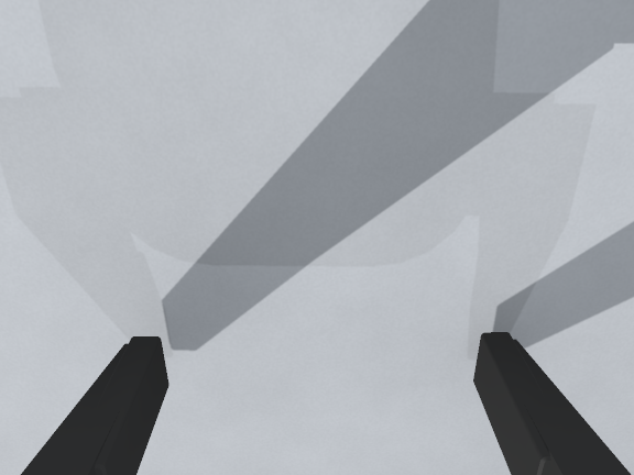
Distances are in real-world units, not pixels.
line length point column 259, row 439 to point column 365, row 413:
32 mm
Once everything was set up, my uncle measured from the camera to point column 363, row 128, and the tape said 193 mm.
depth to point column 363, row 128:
193 mm
